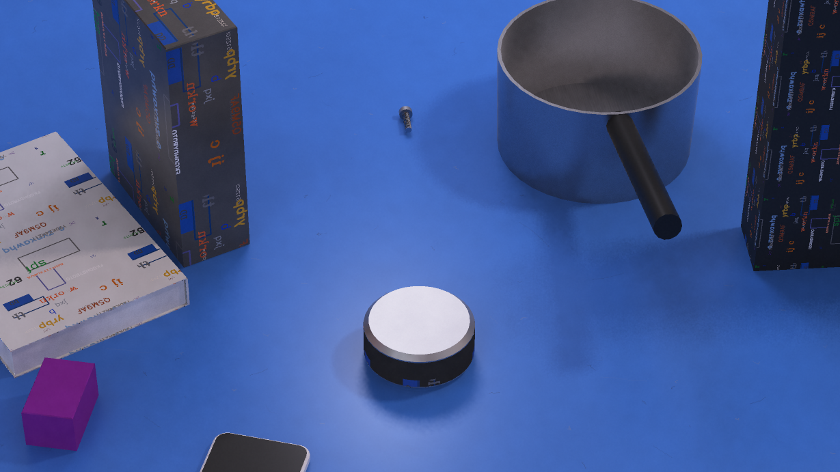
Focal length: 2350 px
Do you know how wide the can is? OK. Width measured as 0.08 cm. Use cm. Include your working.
0.08 cm can't be right, so I'll go by the picture.
Distance from the camera ~ 177.5 cm
Edge pixels: (363, 337), (474, 337)
Span in pixels = 474 - 363 = 111 px
Real span = distance from the camera * span in pixels / focal length = 177.5 * 111 / 2350 = 8.4 cm
